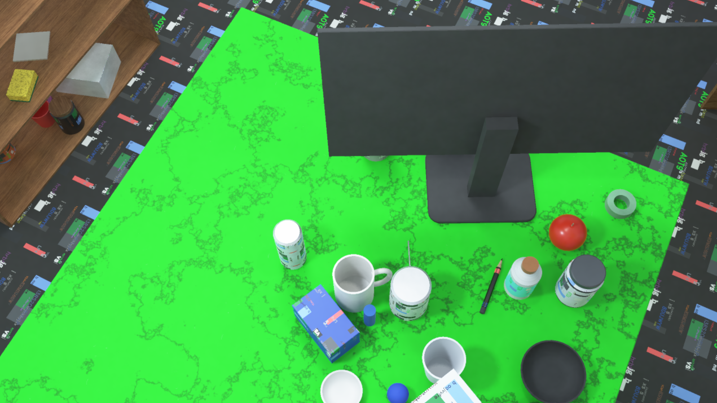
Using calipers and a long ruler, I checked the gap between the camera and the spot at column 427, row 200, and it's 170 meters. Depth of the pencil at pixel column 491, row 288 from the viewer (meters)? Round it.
1.5 meters

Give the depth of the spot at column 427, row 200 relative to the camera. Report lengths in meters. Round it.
I think there's been a mix-up: it looks like 1.6 meters, not 170 meters.

